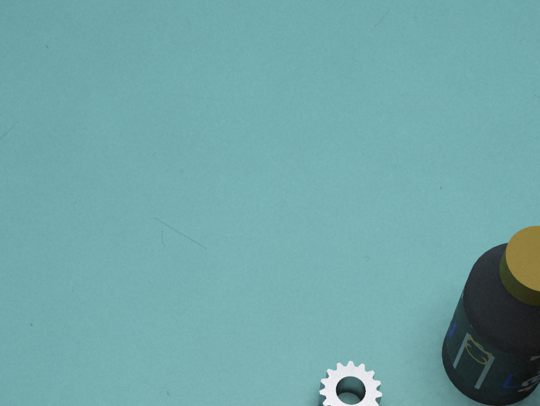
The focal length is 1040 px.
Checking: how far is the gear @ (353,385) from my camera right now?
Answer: 49.1 cm
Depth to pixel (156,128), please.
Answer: 57.6 cm
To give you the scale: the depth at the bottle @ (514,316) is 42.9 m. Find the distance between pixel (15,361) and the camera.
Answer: 50.7 cm
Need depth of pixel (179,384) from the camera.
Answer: 50.2 cm
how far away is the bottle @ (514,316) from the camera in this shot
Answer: That 42.9 m doesn't fit this picture. I'd estimate 42.9 cm.
